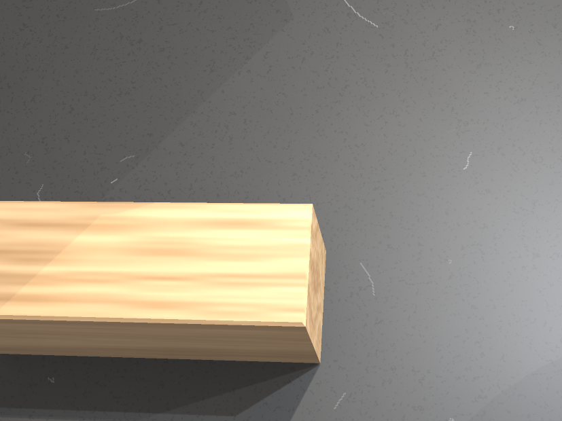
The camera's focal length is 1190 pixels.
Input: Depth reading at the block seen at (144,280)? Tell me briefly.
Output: In camera coordinates, the block seen at (144,280) has a depth of 50.9 cm.
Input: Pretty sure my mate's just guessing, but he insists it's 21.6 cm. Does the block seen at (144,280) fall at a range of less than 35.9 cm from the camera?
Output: Nope.
